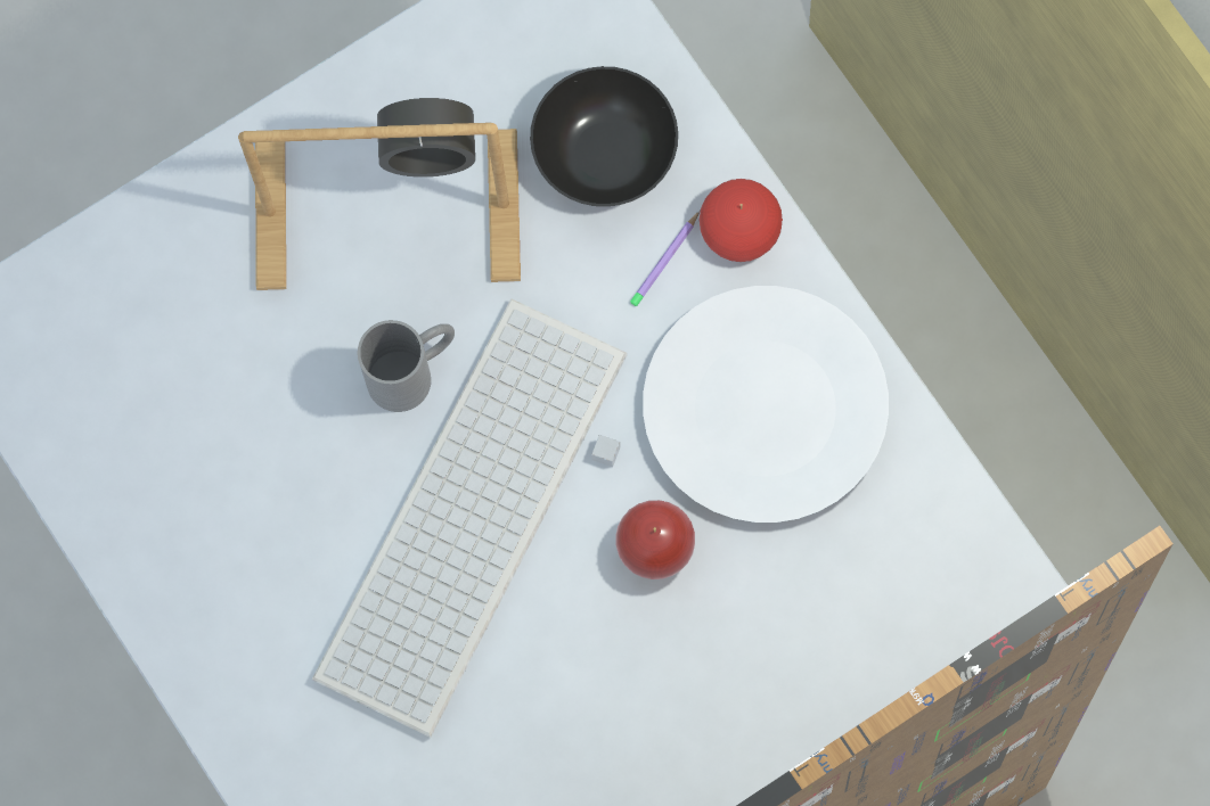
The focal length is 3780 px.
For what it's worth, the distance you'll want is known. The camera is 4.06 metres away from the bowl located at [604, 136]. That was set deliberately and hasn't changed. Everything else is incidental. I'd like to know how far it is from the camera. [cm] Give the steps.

Depth = 406.0 cm, as given
Answer: 406.0 cm
